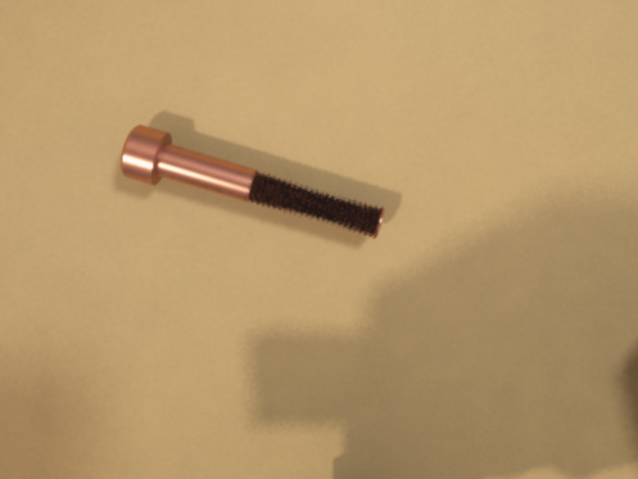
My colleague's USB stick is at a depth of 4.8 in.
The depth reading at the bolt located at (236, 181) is 4.2 in.
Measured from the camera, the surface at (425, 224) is 4.4 in away.
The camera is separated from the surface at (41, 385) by 5.1 in.
